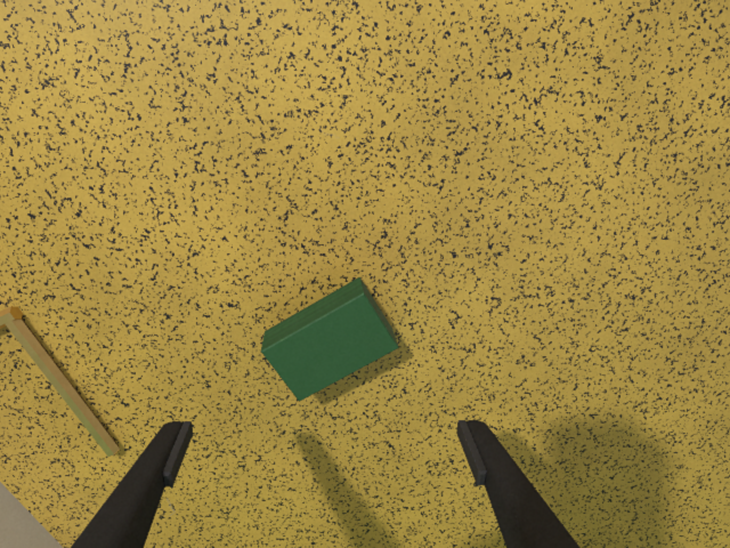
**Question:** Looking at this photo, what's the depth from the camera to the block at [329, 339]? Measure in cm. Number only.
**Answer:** 15.5

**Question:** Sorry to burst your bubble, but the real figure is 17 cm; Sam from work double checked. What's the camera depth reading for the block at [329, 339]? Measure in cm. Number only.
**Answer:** 17

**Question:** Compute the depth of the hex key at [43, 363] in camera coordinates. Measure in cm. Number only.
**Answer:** 17.4

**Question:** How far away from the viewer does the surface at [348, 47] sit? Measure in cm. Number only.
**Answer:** 15.2

